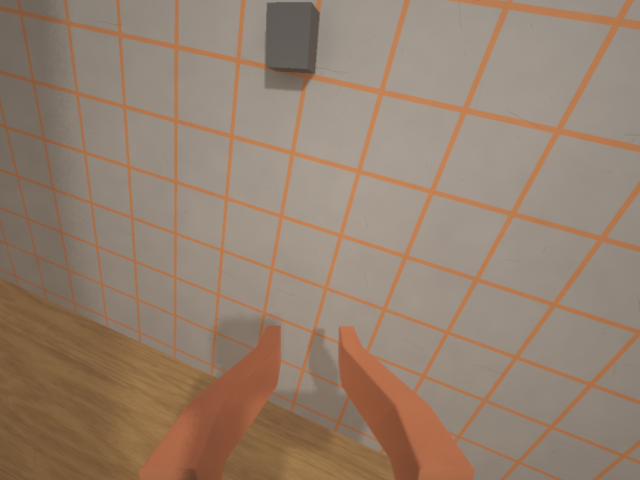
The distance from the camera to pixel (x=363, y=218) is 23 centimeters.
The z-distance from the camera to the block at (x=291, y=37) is 18 centimeters.
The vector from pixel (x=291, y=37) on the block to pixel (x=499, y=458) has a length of 41 centimeters.
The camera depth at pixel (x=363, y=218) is 23 centimeters.
